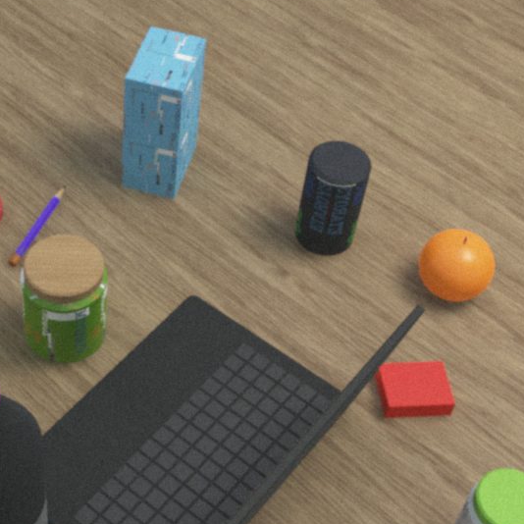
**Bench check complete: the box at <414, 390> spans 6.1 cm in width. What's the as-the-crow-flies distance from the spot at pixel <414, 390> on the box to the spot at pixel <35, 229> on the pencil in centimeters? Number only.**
37.9

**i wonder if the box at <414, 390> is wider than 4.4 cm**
Yep

